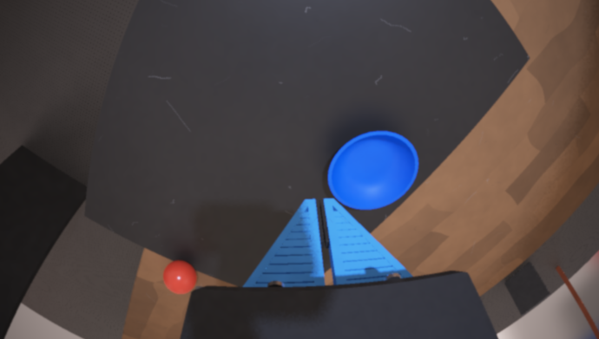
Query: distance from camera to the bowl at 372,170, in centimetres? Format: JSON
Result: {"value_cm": 25.3}
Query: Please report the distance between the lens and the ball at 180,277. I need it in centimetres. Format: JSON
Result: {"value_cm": 29.1}
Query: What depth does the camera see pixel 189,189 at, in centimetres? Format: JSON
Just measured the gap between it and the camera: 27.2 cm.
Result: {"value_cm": 27.2}
